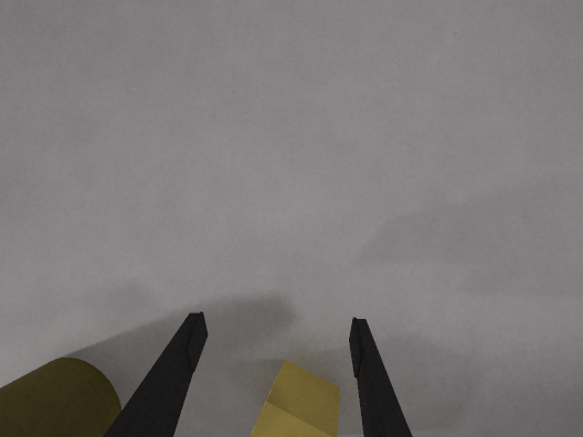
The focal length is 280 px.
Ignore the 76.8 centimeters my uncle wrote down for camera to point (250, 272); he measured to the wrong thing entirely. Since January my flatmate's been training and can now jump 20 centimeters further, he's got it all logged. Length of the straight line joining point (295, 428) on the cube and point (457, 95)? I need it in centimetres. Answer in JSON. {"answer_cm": 19.4}
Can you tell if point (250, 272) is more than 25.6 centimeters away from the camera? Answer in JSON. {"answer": false}
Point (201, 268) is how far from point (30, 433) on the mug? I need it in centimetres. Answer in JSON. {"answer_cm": 13}
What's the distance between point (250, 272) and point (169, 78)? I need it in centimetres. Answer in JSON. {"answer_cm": 13.2}
